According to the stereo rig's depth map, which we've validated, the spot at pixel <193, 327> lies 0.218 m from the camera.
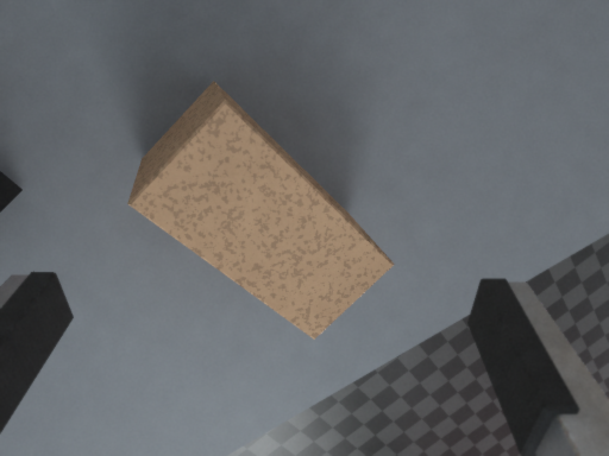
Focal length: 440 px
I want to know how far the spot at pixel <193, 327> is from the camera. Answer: The spot at pixel <193, 327> has a depth from the camera of 0.218 m.
